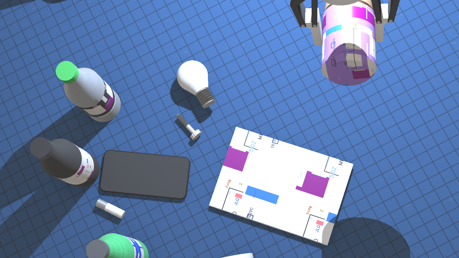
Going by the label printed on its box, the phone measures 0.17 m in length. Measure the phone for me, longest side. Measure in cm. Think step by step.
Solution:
Actual span = 17.0 cm (as stated)
There's nothing to calculate: the length is 17.0 cm.
